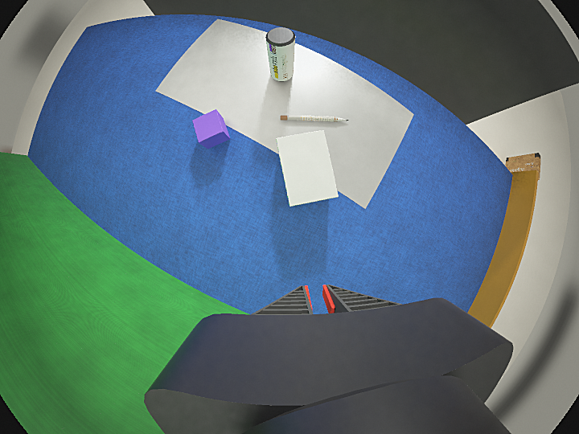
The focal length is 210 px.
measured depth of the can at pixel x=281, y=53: 30.2 cm
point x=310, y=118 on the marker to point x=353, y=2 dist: 60.8 cm
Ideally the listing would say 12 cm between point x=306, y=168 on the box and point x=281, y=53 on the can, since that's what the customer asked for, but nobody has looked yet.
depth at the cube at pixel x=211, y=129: 36.5 cm
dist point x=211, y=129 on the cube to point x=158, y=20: 56 cm
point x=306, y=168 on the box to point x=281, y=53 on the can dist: 22.3 cm
